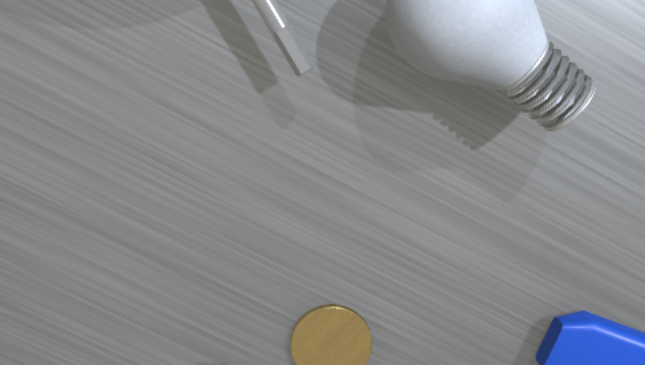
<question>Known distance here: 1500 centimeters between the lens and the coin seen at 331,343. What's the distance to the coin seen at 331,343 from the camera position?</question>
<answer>About 16.9 centimeters, going by the photo. Is 1500 centimeters a typo?</answer>
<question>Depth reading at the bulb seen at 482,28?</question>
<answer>Roughly 12.7 centimeters from the viewpoint.</answer>
